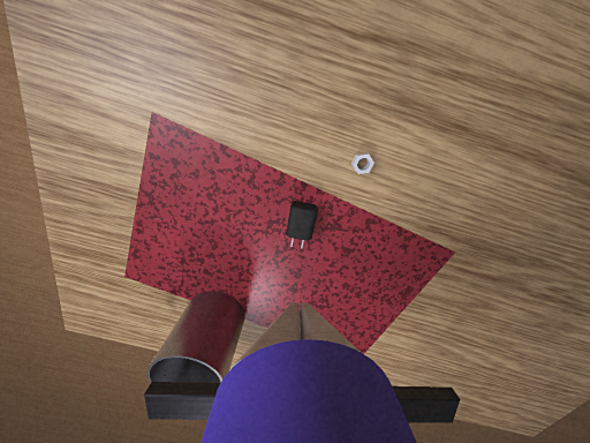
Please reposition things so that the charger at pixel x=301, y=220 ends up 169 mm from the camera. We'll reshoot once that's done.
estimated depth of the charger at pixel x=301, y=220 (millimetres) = 252
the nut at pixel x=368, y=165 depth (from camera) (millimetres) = 242
